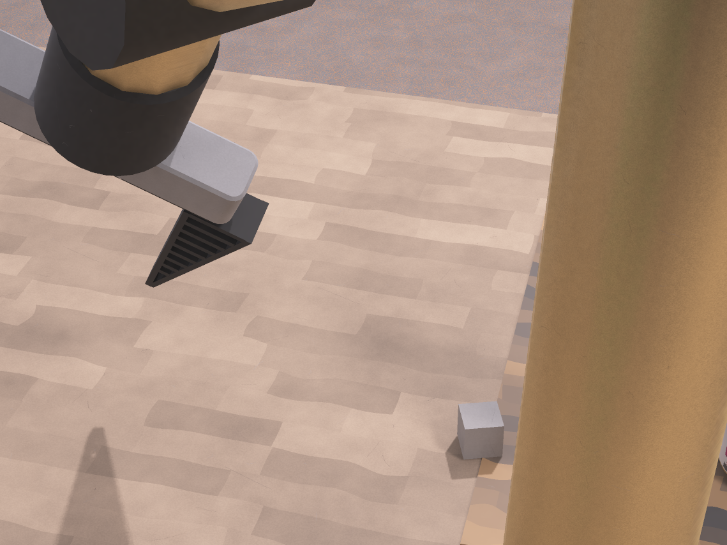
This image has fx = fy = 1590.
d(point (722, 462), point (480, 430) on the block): 12.9 centimetres
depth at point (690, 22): 38.1 centimetres
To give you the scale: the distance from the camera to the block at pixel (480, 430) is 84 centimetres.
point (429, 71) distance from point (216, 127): 170.8 centimetres
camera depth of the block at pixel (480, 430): 84 centimetres
